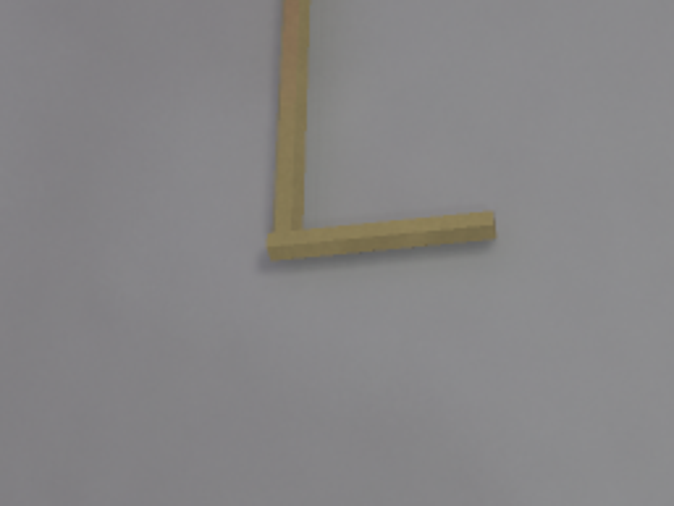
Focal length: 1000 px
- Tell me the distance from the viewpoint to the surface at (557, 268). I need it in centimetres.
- About 11.9 cm.
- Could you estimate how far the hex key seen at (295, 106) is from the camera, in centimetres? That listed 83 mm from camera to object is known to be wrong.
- About 13.6 cm.
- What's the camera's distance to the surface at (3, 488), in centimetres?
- About 12.3 cm.
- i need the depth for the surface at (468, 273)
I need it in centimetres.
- About 12.2 cm.
